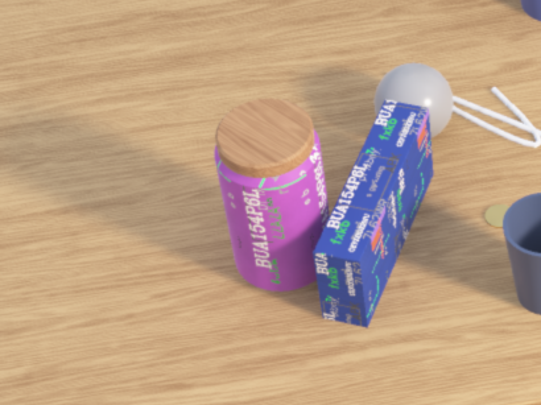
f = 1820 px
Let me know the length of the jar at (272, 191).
16 cm
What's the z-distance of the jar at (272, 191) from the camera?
138 cm
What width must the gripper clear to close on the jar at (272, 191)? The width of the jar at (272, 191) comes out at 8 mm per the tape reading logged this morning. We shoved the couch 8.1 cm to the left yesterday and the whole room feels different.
About 8 cm, going by the photo. Is 8 mm a typo?
